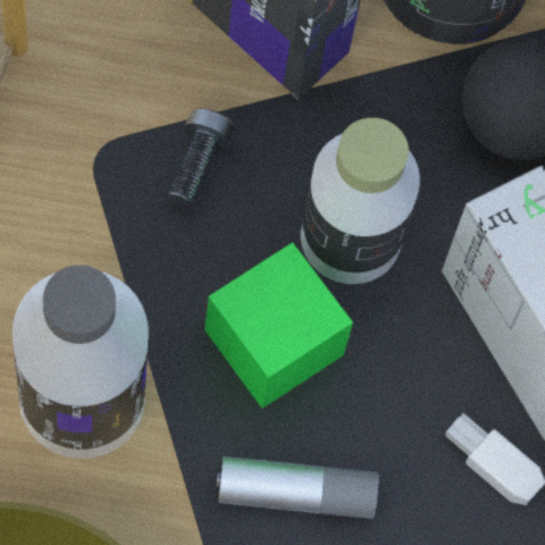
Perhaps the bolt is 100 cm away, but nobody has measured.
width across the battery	2 cm
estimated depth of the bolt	118 cm
